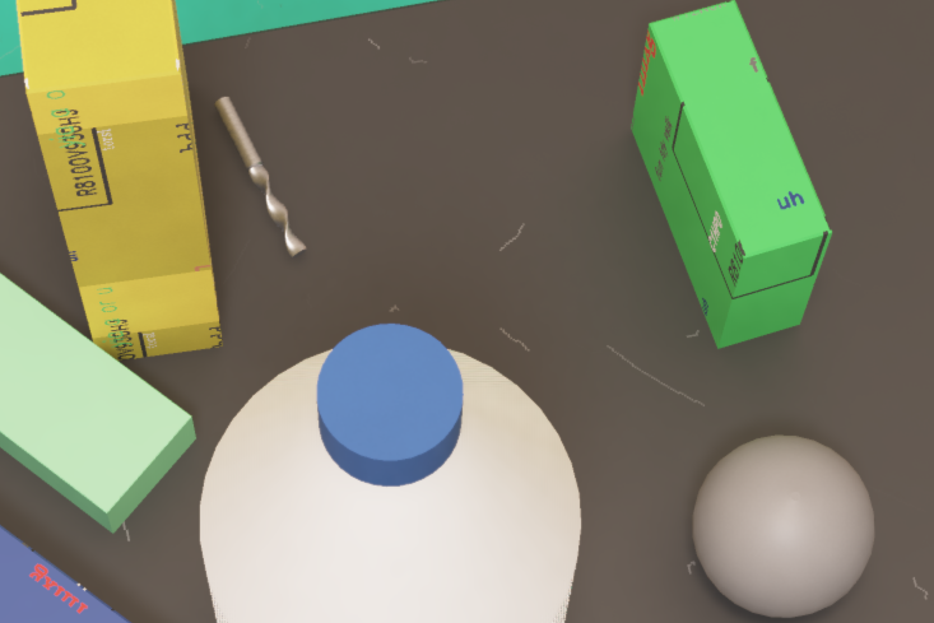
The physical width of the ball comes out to 0.055 m.
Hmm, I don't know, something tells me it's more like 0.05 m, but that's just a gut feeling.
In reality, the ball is 0.055 m wide.
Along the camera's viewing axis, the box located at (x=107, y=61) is 0.709 m out.
